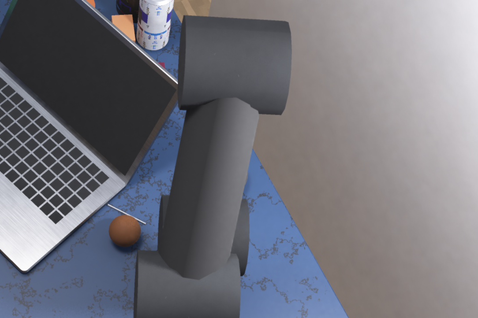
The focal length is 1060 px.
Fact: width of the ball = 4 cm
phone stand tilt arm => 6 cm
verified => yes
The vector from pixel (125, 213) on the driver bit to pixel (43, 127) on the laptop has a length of 17 cm.
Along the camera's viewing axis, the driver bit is 140 cm out.
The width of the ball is 4 cm.
